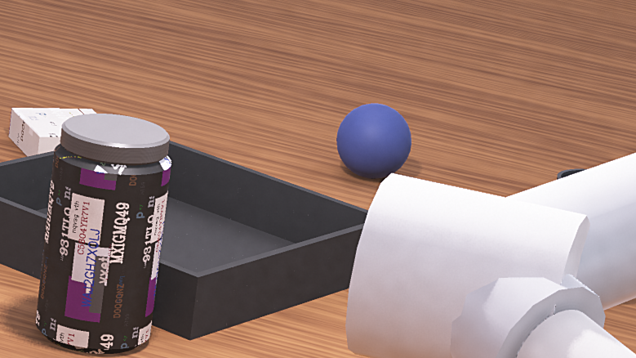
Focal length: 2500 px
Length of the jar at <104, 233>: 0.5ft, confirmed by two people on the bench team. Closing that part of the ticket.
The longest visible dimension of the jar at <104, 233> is 0.5ft.
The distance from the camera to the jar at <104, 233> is 5.2ft.
